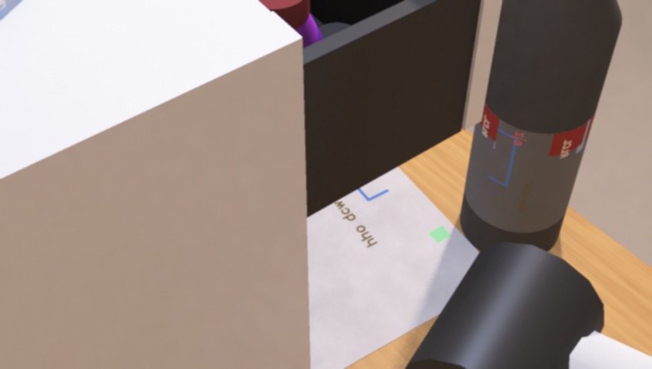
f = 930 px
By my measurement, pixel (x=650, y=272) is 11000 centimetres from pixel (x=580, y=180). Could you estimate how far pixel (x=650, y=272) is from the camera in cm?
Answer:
Depth: 78.9 centimetres.
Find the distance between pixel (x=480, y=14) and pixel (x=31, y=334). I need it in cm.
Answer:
About 24 centimetres apart.
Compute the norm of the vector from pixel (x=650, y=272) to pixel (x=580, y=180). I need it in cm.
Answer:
11000 centimetres can't be right. It looks like about 104.8 centimetres.
